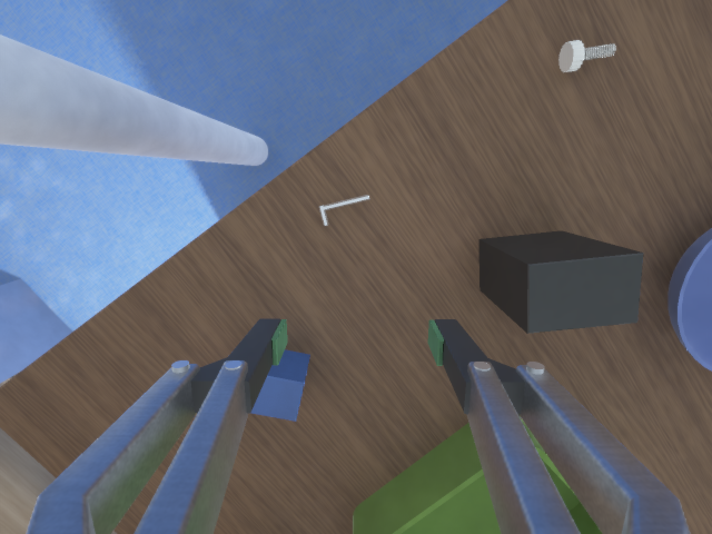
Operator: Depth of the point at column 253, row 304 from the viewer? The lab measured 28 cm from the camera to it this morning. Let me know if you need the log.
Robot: The depth is 28 cm.
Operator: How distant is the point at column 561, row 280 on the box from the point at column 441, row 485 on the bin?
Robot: Straight line: 18.1 cm.
